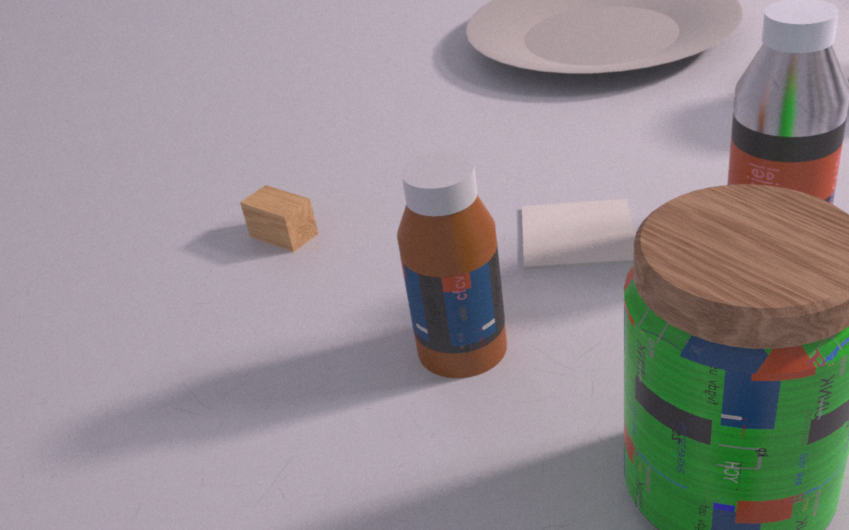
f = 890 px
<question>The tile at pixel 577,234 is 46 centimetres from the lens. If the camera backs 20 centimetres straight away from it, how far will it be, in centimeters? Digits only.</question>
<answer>66</answer>
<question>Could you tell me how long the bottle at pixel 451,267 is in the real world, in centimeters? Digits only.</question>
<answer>9.9</answer>
